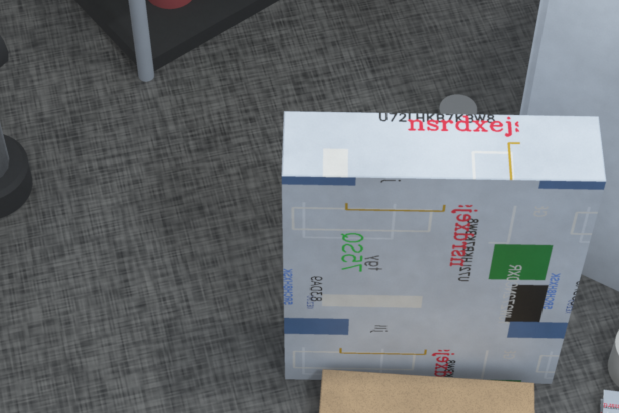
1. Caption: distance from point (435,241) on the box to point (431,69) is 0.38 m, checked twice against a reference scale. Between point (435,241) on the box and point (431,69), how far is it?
0.38 m
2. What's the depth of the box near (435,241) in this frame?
1.06 m
